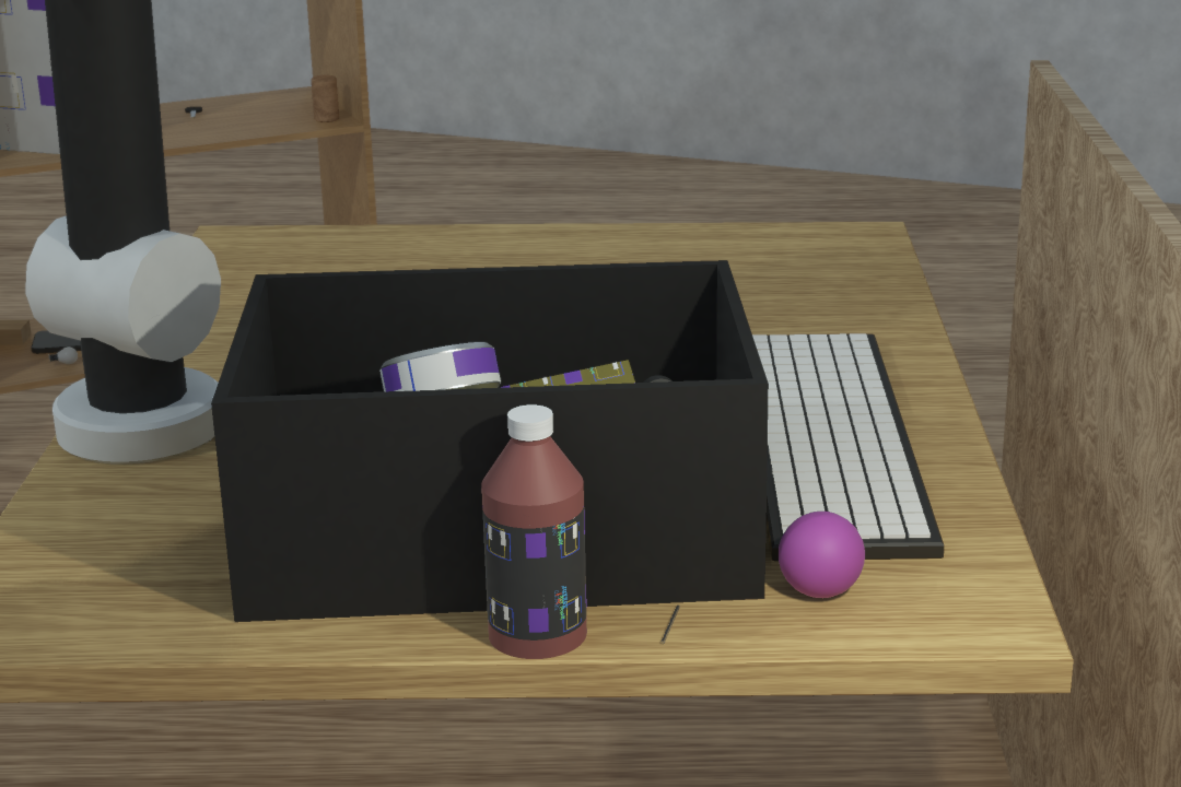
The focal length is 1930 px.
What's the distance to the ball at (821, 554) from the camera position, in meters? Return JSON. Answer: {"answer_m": 1.37}
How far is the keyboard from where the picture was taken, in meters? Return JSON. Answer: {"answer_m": 1.61}
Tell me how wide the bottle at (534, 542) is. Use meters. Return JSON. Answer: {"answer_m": 0.07}
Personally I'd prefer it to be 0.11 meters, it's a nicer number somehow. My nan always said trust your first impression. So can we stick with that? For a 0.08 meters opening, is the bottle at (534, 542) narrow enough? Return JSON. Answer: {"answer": true}
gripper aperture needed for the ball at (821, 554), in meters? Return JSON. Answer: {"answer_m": 0.06}
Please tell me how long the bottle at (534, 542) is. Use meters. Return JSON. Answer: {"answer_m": 0.18}
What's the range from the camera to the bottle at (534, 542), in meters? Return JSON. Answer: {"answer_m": 1.29}
